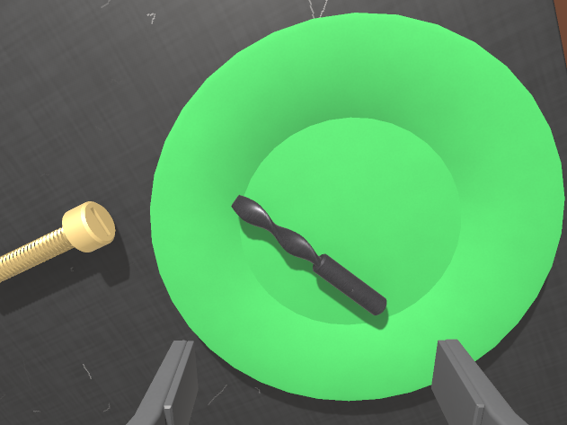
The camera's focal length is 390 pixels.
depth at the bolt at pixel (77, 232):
7.2 inches
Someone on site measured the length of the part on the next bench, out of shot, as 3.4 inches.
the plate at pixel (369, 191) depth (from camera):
7.5 inches
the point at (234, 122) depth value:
6.9 inches
